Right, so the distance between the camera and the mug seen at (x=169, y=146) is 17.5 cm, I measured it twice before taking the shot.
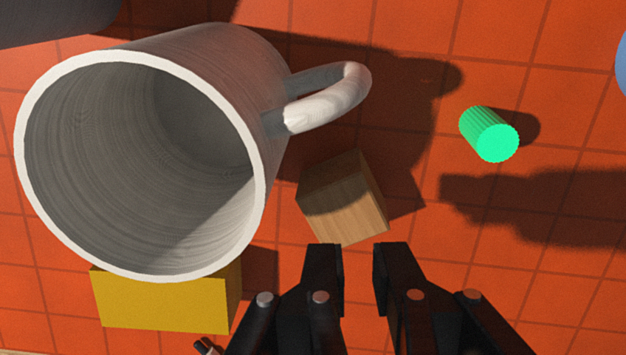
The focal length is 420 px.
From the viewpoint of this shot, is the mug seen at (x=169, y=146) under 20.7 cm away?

Yes.

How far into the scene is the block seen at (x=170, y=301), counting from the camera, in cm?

18.4 cm.

